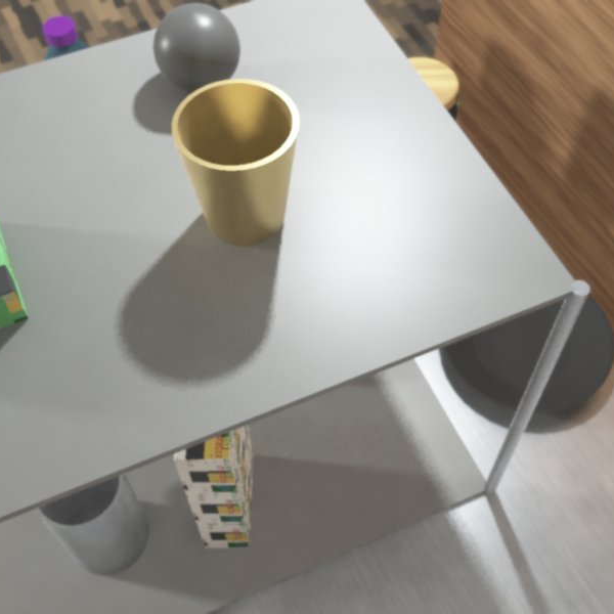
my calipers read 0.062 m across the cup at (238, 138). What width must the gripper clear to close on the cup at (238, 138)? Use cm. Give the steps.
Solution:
Physical span ~ 6.2 cm (from the question)
No estimate is needed, so the answer is 6.2 cm.
